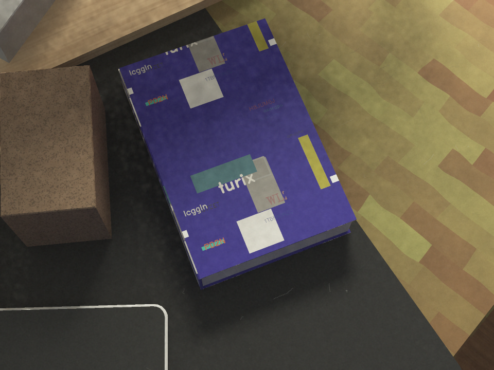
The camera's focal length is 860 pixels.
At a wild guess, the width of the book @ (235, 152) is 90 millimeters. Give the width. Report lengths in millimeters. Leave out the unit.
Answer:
125
